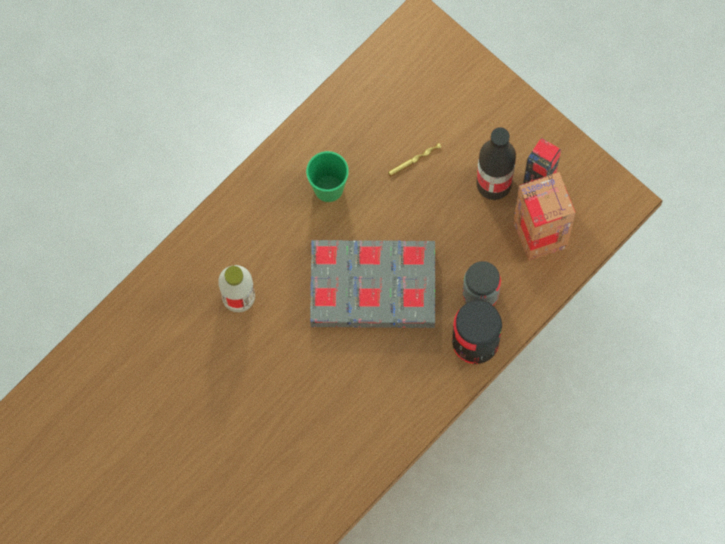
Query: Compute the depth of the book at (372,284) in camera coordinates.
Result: 391 centimetres
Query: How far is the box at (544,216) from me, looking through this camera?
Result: 378 centimetres
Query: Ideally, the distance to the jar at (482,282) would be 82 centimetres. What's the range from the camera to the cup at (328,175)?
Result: 400 centimetres
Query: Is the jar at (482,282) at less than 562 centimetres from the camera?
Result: yes
